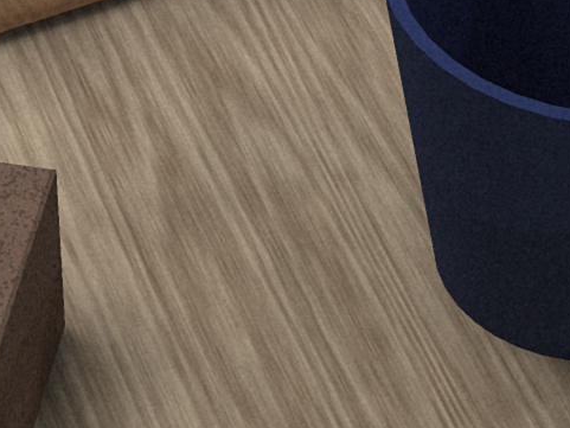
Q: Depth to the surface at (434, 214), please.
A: 26in.
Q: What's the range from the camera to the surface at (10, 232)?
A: 24.7in.
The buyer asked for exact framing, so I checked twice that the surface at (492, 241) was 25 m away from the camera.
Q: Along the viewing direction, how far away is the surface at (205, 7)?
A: 29in.
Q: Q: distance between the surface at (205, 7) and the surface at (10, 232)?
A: 4.9in.
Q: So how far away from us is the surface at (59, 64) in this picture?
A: 28.5in.
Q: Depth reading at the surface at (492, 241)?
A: I think there's been a mix-up: it looks like 25.3in, not 25 m.
